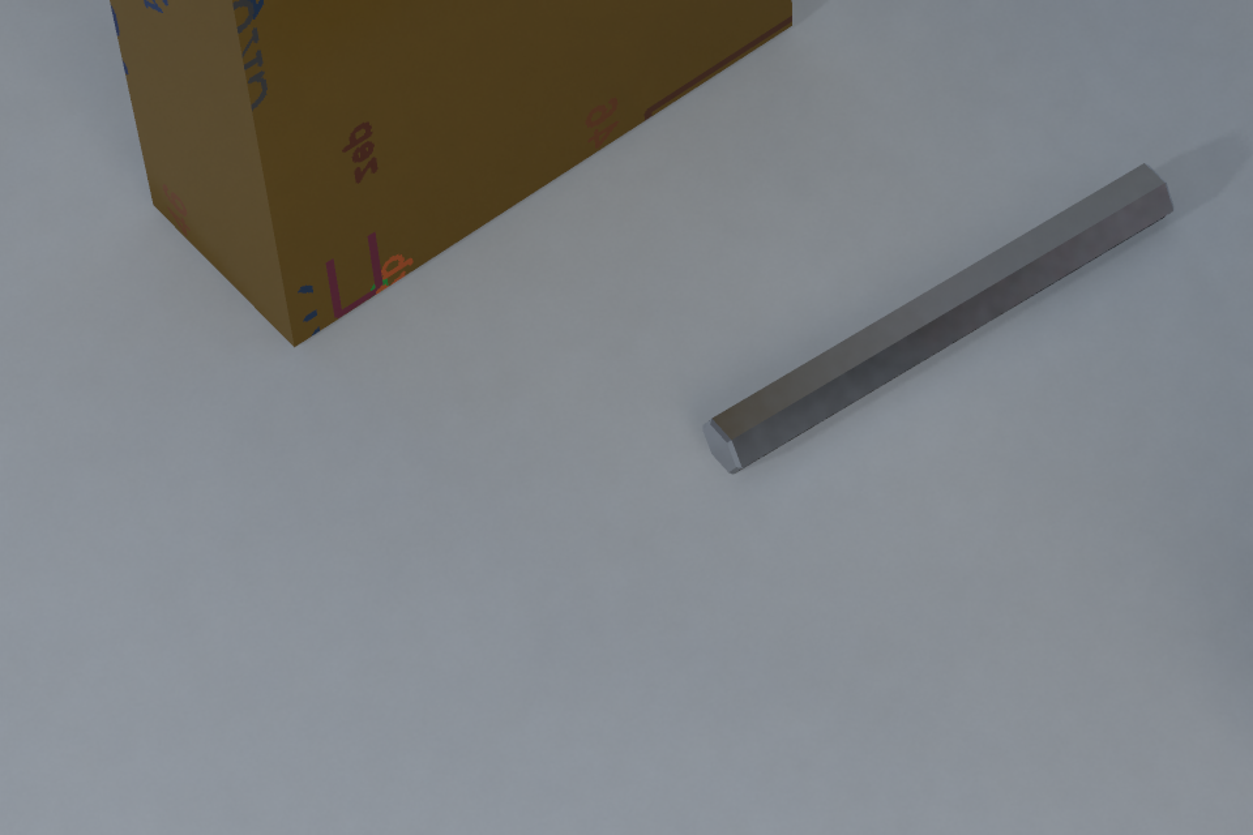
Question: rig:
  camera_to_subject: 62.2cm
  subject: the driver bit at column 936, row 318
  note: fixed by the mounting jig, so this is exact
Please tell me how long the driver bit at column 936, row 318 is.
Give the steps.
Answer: Depth ≈ 62.2 cm, as given
Edge pixels: (711, 452), (1165, 182)
Size in pixels = √((1165 - 711)² + (452 - 182)²) = 528 px
Focal length ≈ 4310 px
Physical size = depth × size in pixels / focal length = 62.2 × 528 / 4310 = 7.6 cm
